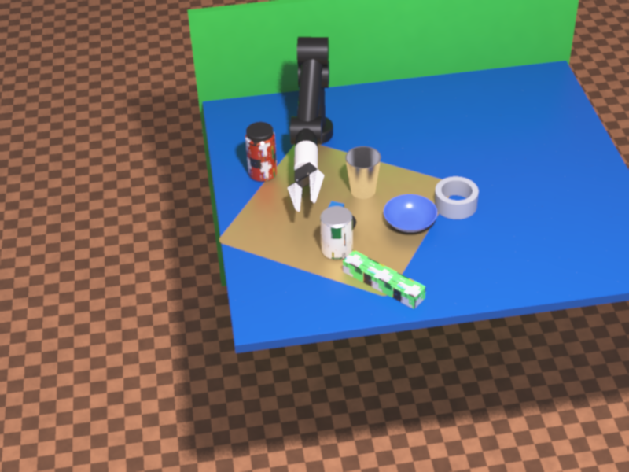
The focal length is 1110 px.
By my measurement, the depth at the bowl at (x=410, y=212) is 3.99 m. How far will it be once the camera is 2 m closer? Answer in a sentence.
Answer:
It works out to 1.99 m.
